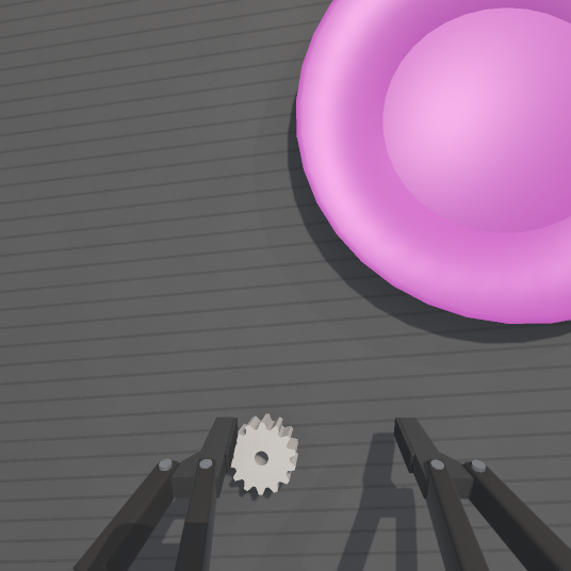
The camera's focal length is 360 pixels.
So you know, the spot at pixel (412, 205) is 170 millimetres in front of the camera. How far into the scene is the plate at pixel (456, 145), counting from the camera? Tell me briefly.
Seen from the camera, the plate at pixel (456, 145) lies at a depth of 172 millimetres.
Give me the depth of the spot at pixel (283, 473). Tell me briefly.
Relative to the camera, the spot at pixel (283, 473) sits at a depth of 156 millimetres.
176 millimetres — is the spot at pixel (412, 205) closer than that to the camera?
Yes.
